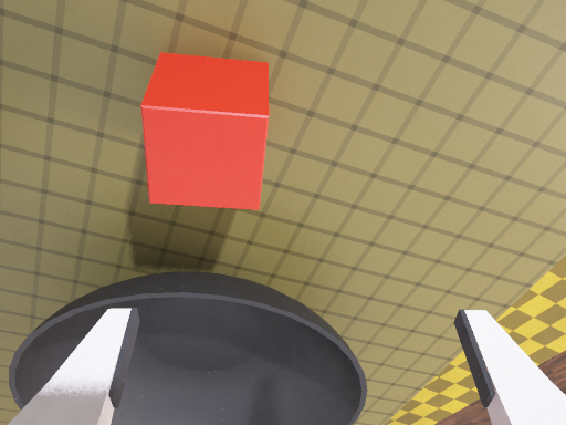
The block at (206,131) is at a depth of 165mm.
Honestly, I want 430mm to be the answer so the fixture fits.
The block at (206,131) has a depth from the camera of 165mm.
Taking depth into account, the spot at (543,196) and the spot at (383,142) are 88mm apart.
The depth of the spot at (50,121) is 207mm.
